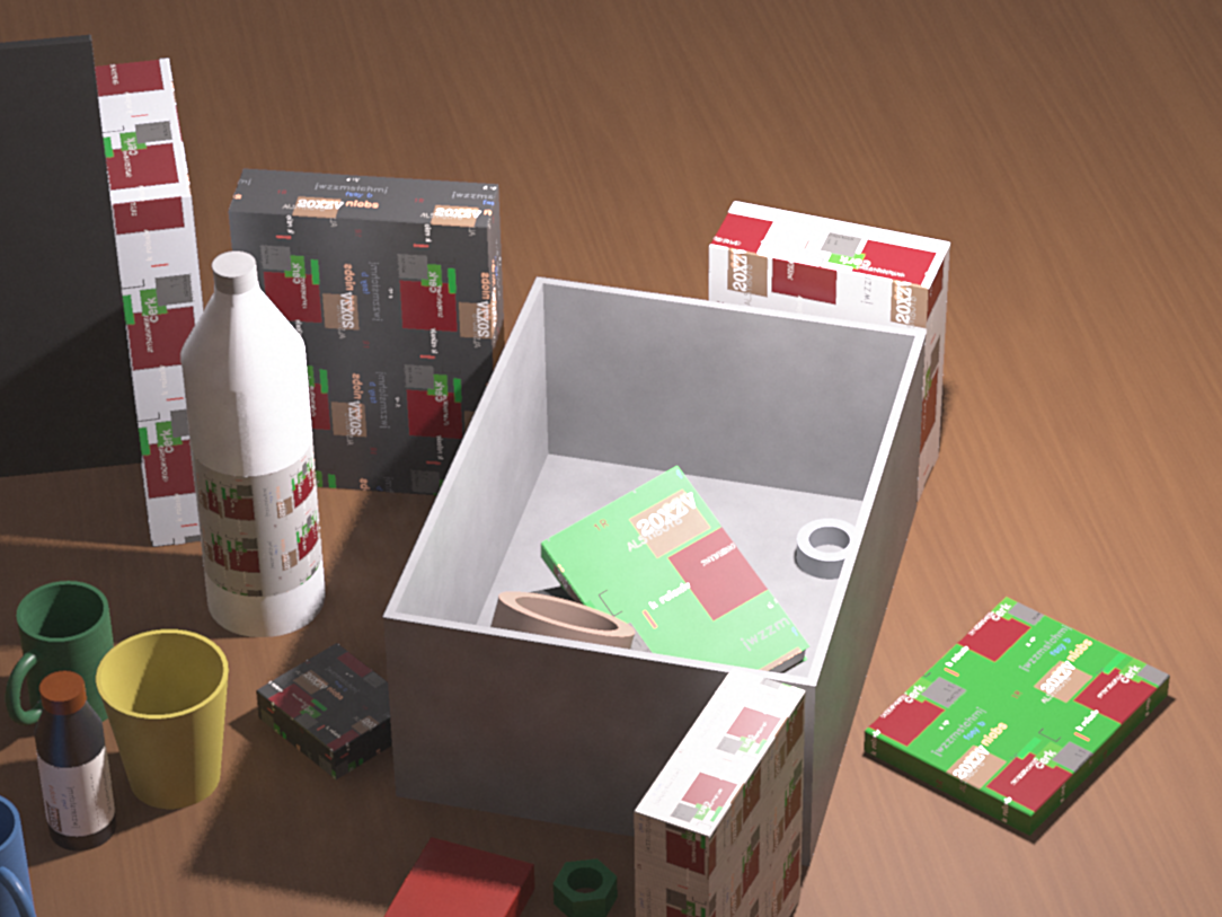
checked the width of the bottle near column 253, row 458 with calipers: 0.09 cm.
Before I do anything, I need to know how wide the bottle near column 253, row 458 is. 0.09 cm can't be right. It looks like about 0.09 m.
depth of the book approximately 2.71 m
